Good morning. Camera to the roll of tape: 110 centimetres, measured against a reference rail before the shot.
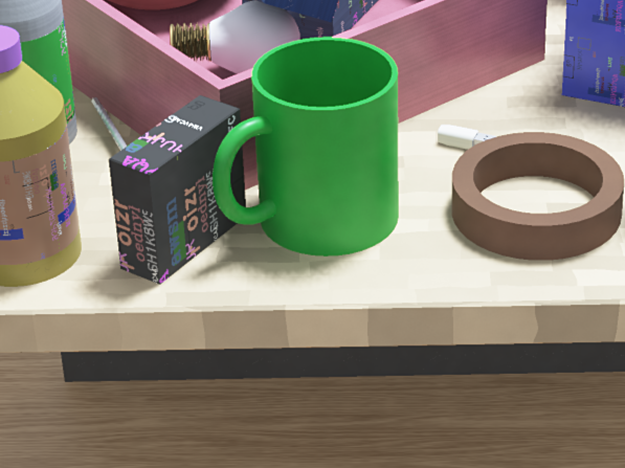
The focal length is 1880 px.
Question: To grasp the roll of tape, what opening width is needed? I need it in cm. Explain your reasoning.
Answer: Distance ≈ 110.0 cm (your figure)
Edges: (451, 196), (623, 196)
Apparent size = 623 − 451 = 172 px
Physical size = distance × apparent size ÷ focal length = 110.0 × 172 ÷ 1880 = 10.1 cm
